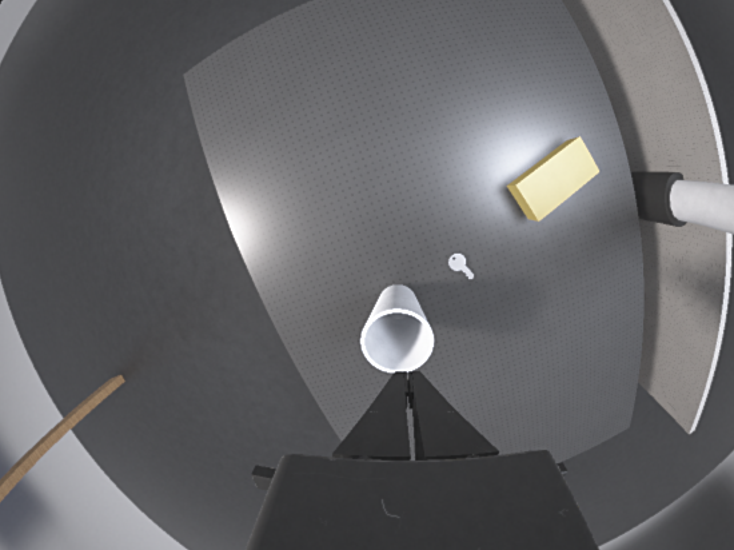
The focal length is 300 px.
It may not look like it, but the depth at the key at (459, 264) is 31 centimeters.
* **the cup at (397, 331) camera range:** 31 centimeters
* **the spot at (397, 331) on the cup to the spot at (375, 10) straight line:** 37 centimeters
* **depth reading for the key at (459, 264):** 31 centimeters
